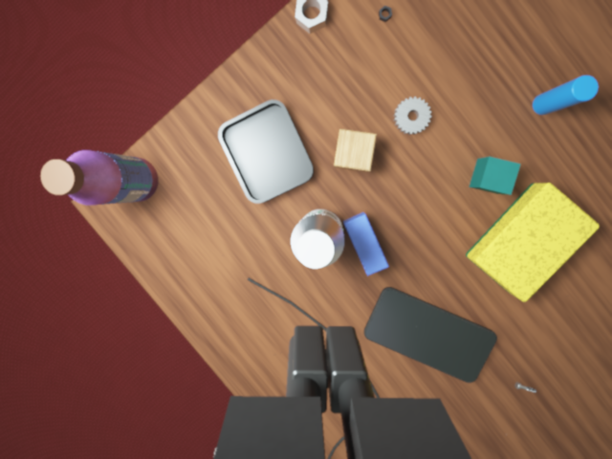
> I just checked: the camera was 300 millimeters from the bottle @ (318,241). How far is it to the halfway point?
150 millimeters.
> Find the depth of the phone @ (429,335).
438 millimeters.
